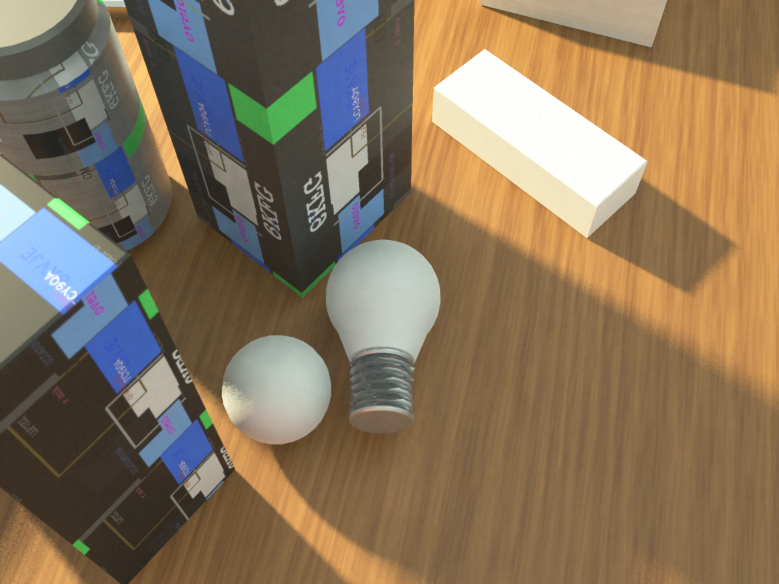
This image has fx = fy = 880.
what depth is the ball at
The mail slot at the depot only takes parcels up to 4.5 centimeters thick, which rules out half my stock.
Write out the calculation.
Real size ≈ 4.1 cm
Endpoints: (222, 389), (330, 389)
Apparent size = 330 - 222 = 108 px
Distance = focal length × real size / apparent size = 880 × 4.1 / 108 = 33.4 cm
